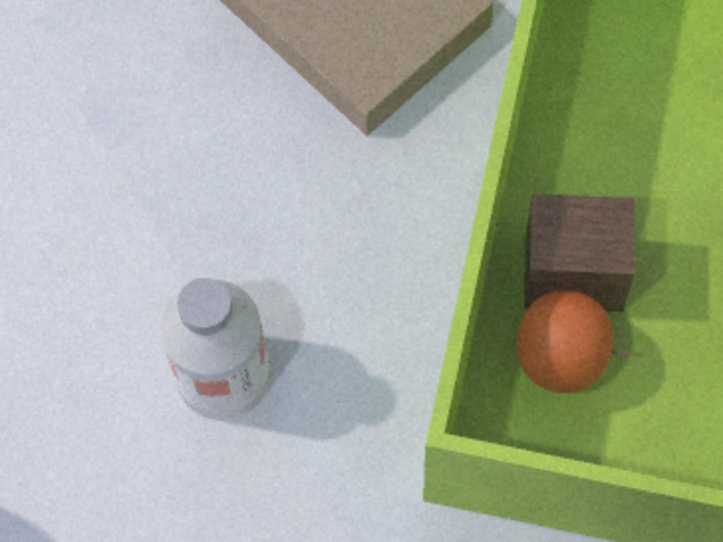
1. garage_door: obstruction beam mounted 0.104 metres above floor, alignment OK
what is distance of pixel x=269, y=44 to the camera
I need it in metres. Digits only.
1.307
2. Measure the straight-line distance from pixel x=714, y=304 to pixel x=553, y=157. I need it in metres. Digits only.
0.141
